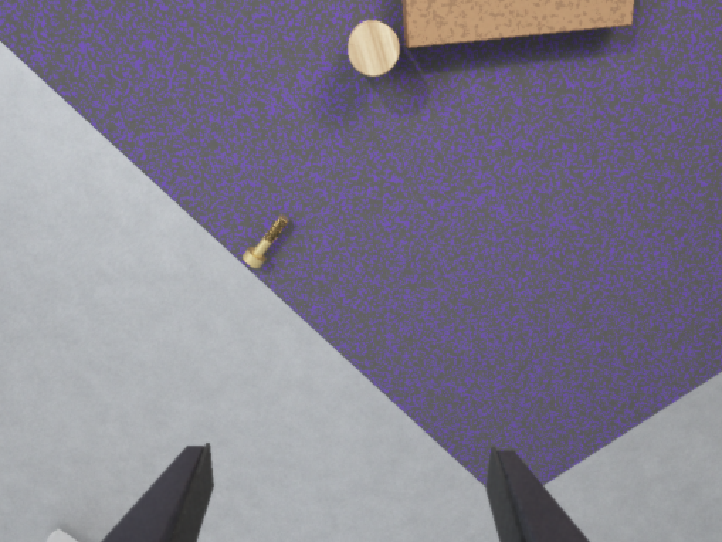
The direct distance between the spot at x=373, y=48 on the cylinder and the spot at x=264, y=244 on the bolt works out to 156 millimeters.
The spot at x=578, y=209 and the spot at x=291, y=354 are 1151 millimeters apart.
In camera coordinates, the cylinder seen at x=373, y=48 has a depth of 335 millimeters.
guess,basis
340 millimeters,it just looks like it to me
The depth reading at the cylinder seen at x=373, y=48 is 335 millimeters.
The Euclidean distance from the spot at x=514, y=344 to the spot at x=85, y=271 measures 1206 millimeters.
